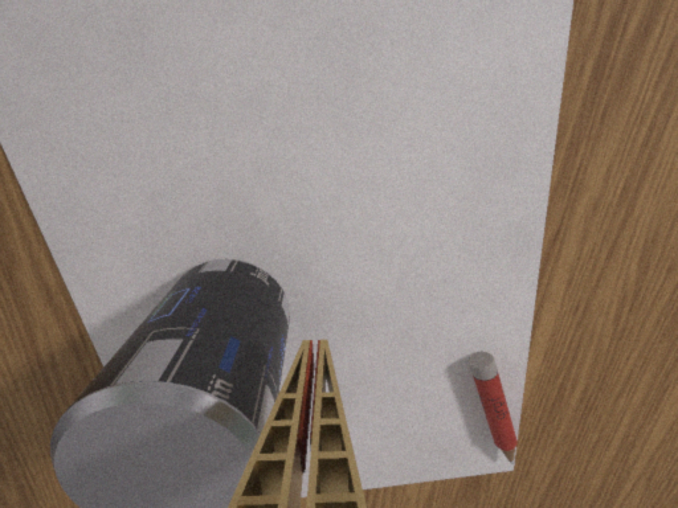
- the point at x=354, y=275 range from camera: 22 centimetres
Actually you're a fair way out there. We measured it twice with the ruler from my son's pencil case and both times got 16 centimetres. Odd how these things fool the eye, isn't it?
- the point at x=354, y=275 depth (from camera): 16 centimetres
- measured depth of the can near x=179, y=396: 8 centimetres
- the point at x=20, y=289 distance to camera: 16 centimetres
